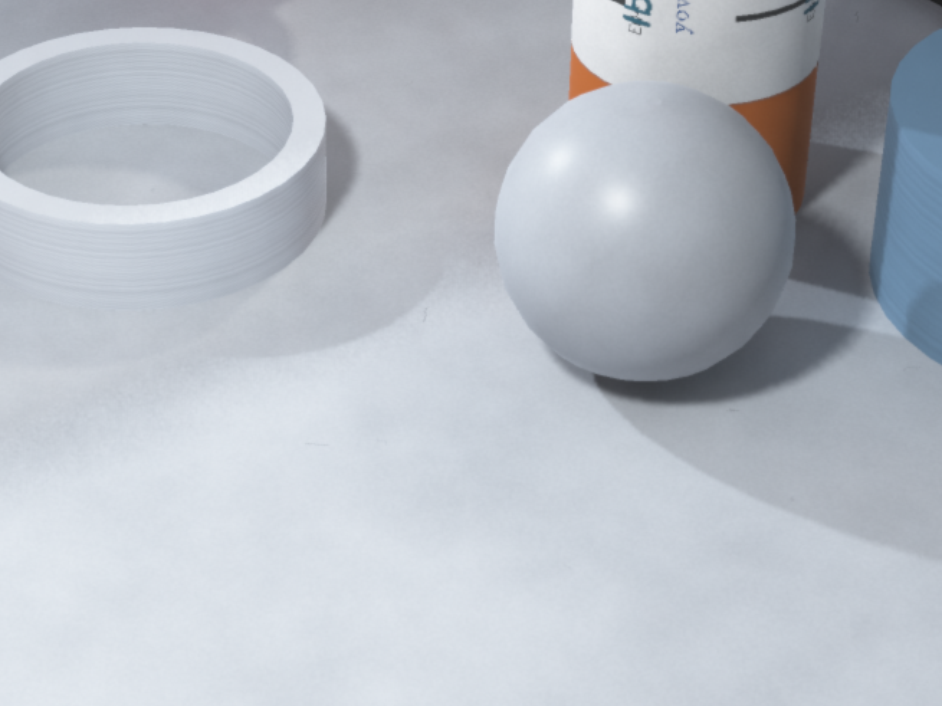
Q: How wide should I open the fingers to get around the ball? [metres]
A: ~0.065 m.
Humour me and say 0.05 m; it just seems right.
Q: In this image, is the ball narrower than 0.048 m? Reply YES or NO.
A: NO.
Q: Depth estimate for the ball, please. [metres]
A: ~0.591 m.
